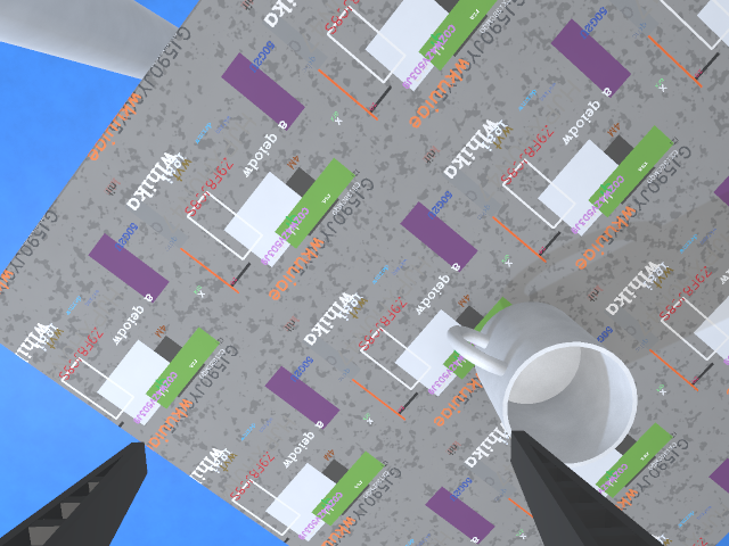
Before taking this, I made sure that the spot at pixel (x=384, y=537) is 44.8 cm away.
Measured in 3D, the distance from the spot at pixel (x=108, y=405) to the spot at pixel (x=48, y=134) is 89.1 cm.
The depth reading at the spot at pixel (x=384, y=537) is 44.8 cm.
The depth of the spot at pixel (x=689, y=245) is 40.7 cm.
